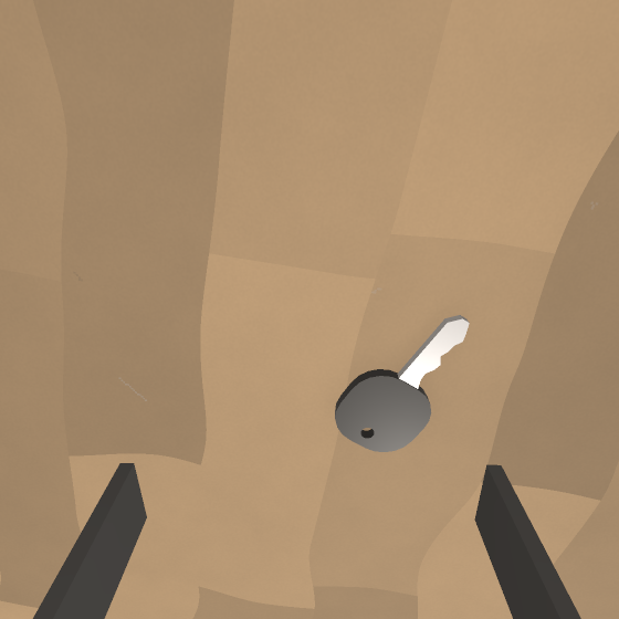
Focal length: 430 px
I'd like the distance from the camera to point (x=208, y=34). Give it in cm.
8.8 centimetres
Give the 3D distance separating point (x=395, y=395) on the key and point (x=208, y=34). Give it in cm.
9.8 centimetres
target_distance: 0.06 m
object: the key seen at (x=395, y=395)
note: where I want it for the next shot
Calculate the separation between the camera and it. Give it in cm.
12 centimetres
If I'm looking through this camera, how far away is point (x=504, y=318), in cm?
11.3 centimetres
